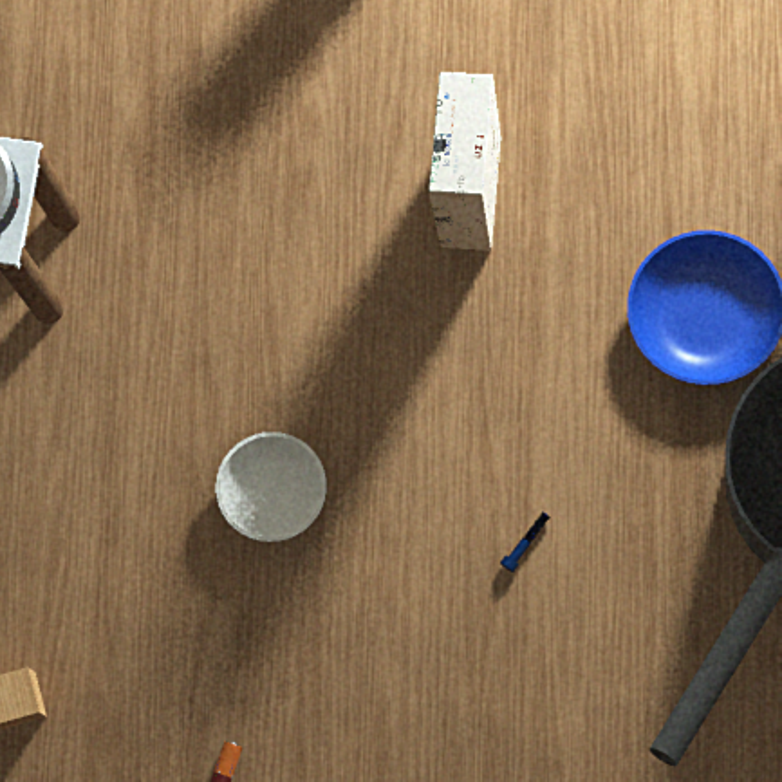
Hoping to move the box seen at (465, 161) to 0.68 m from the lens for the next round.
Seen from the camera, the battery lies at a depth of 2.6 m.
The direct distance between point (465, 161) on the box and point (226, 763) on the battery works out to 0.47 m.
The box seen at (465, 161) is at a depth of 2.5 m.
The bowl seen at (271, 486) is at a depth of 2.64 m.
